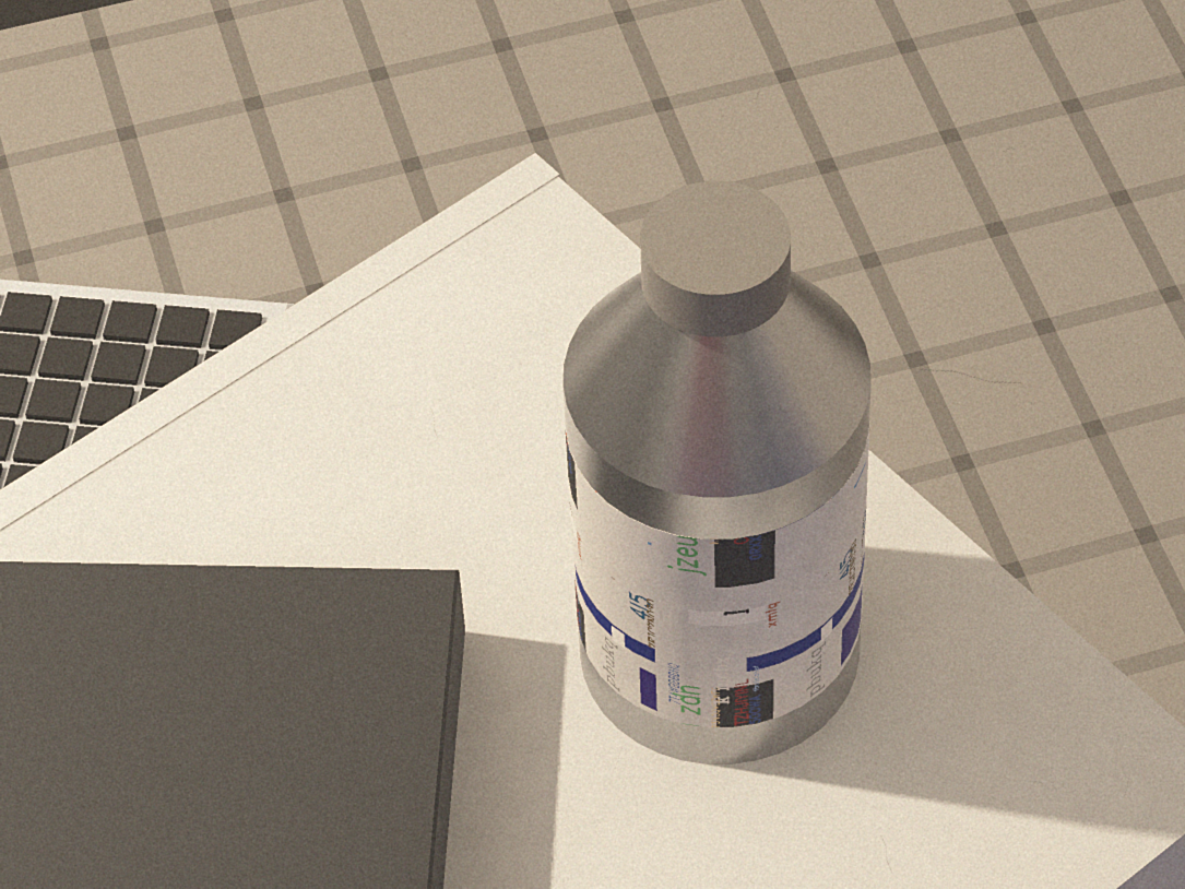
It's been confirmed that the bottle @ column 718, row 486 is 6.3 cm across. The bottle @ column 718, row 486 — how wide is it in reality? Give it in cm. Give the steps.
Physical size = 6.3 cm (as stated)
There's nothing to calculate: the width is 6.3 cm.
